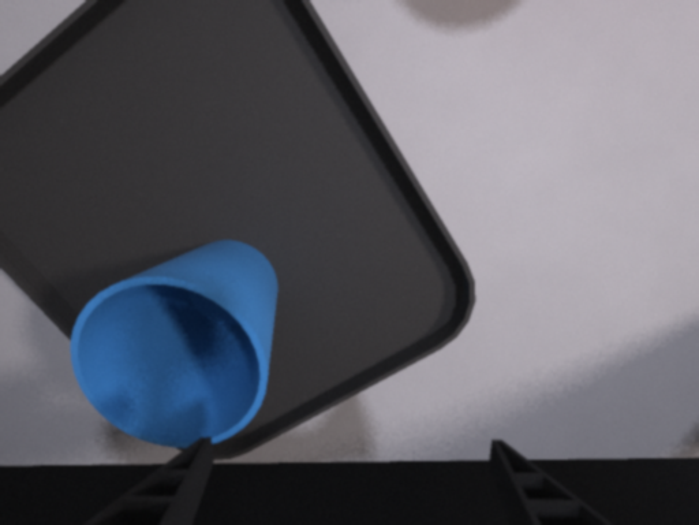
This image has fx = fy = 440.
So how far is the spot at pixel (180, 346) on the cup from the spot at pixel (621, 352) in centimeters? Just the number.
26.3
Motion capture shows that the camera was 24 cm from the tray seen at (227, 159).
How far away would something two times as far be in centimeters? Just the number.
48
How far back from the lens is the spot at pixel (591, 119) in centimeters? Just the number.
23.1
